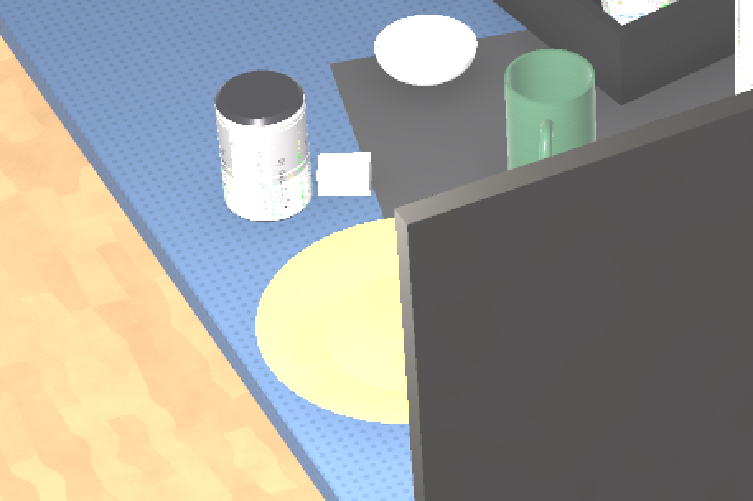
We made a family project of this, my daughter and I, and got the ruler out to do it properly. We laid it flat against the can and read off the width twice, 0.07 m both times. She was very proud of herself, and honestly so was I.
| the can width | 0.07 m. |
